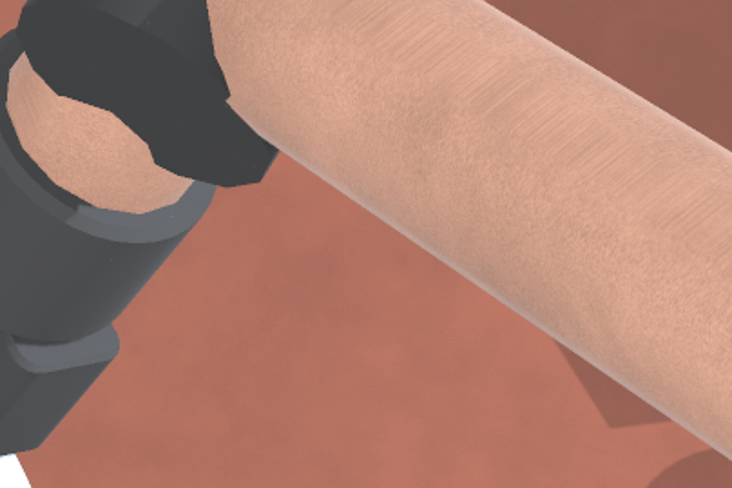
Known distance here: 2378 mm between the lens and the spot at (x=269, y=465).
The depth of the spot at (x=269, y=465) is 2378 mm.
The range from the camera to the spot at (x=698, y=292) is 1336 mm.
